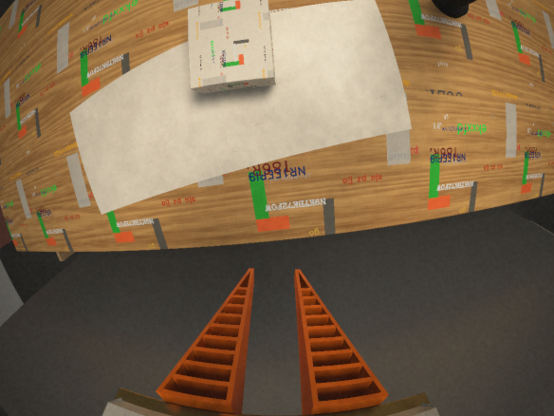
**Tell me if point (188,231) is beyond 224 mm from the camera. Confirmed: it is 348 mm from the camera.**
yes

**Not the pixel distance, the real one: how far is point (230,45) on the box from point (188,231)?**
I get 268 mm.

